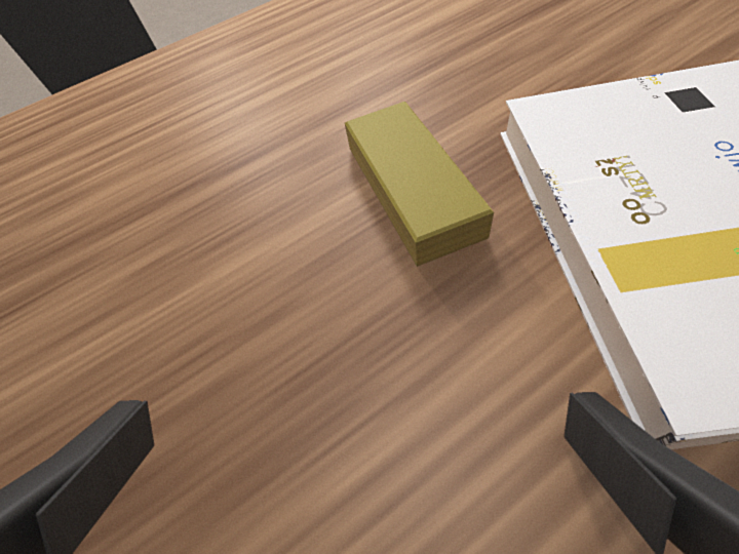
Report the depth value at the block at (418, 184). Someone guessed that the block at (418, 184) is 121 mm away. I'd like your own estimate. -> Approximately 145 mm.
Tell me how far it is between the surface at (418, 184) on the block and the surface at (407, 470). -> Approximately 95 mm.
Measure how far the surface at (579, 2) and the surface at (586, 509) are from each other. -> Approximately 268 mm.
